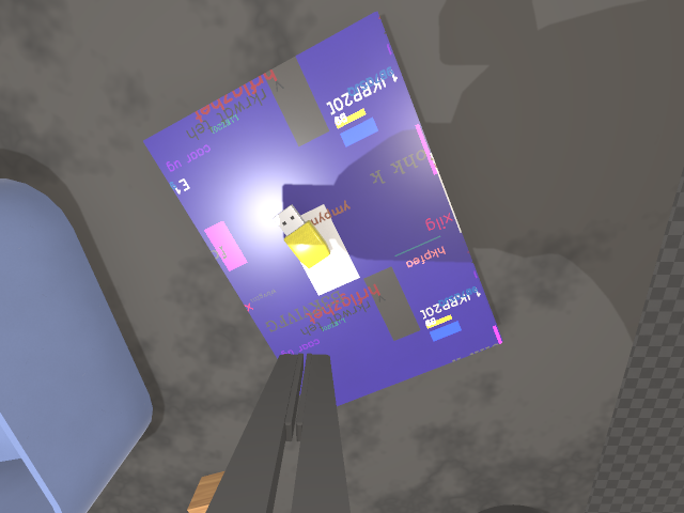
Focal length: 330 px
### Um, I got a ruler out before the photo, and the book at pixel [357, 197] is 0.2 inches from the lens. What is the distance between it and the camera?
About 7 inches, going by the photo. Is 0.2 inches a typo?

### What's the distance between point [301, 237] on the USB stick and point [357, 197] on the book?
Approximately 1.4 inches.

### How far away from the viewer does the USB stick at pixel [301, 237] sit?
About 7 inches from the camera.

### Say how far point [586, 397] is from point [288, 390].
It comes to 9.7 inches.

